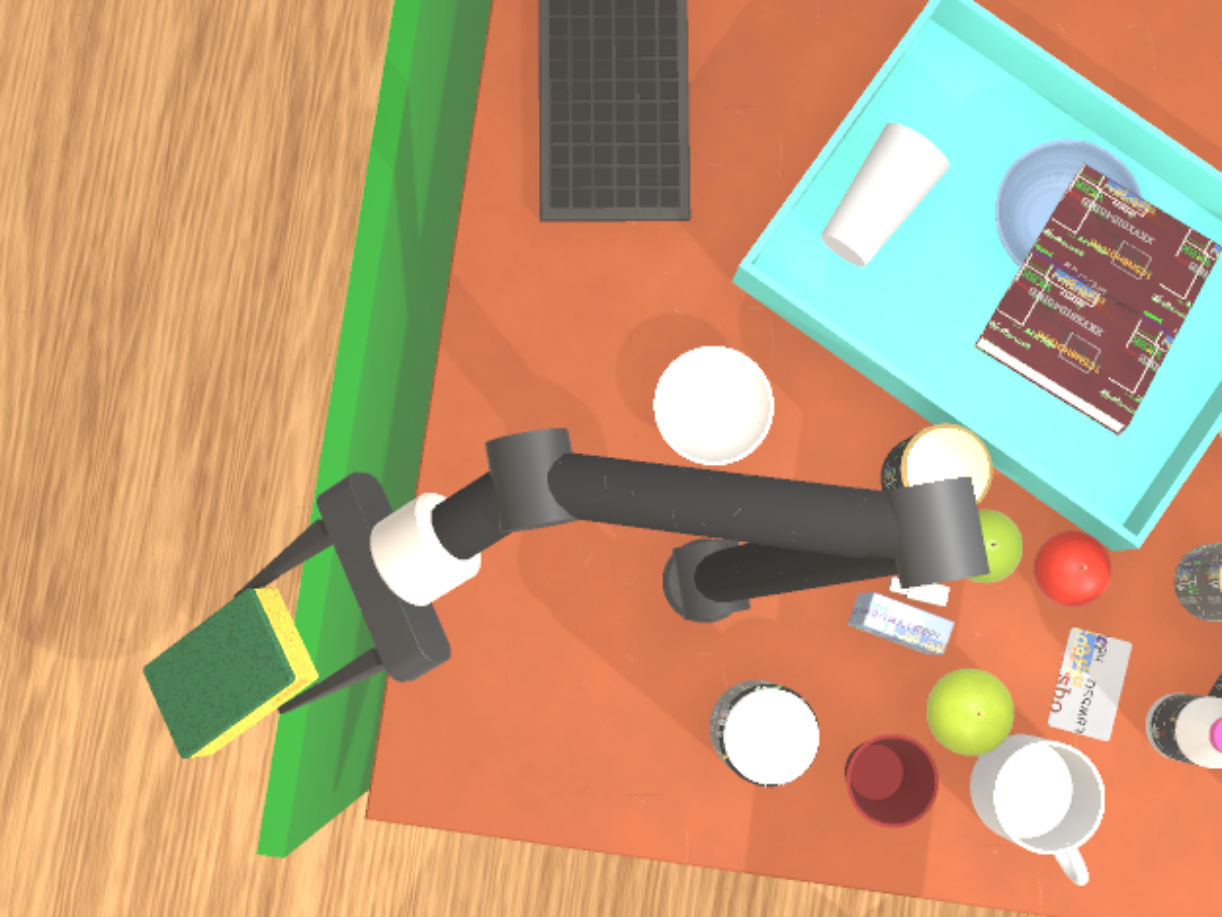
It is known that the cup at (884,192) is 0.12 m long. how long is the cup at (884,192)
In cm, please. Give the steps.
Physical size ~ 12.0 cm (your figure)
Answer: 12.0 cm
